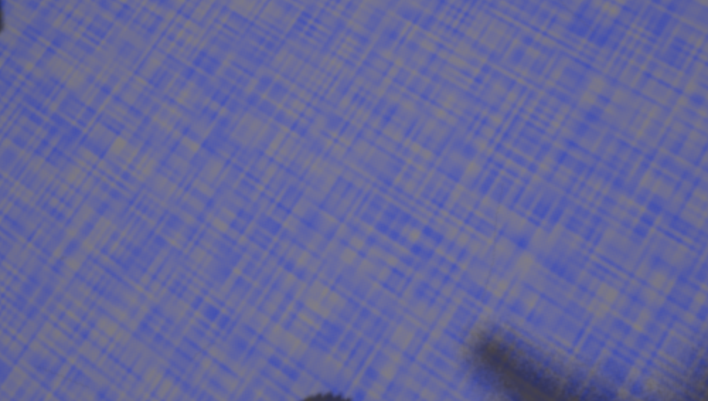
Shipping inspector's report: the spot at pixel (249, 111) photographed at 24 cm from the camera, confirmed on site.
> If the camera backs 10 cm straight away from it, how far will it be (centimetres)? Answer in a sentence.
That comes to 34 cm.
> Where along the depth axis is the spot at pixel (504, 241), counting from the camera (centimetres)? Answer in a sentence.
It's 21.4 cm away.
